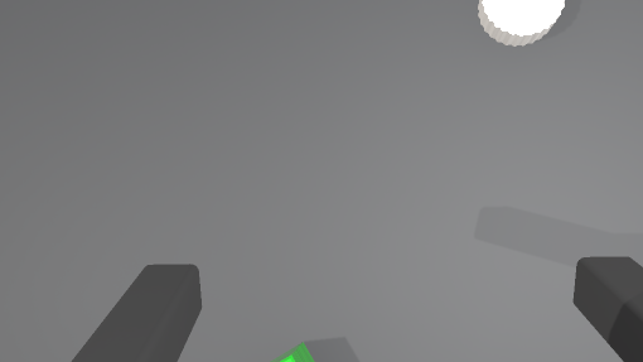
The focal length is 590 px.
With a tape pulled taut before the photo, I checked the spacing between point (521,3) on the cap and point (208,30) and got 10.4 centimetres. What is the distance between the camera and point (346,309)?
Depth: 19.3 centimetres.
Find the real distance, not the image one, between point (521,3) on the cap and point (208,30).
10.4 centimetres, as you mentioned.
